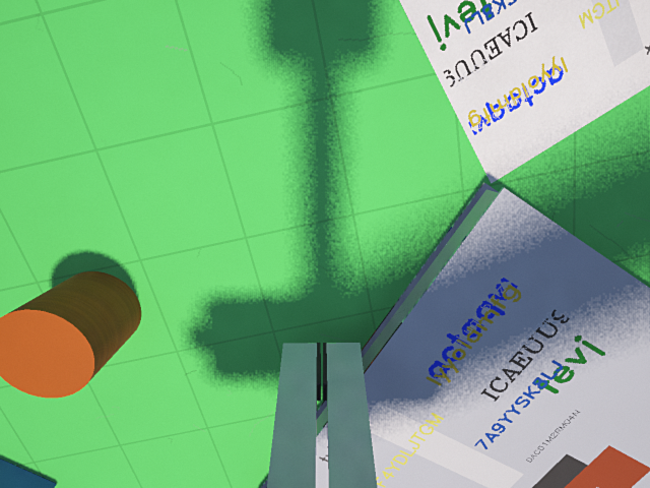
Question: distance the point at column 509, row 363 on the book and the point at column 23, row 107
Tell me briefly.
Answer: 19 cm

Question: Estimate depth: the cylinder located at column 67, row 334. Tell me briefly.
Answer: Its depth is about 10 cm.

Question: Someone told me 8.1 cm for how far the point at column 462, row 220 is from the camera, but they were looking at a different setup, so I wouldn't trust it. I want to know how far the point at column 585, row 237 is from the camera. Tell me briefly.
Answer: Around 12.9 cm.

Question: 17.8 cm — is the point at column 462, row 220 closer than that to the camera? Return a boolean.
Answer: true

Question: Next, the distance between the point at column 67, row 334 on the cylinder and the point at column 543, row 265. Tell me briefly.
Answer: That's roughly 15.4 cm.

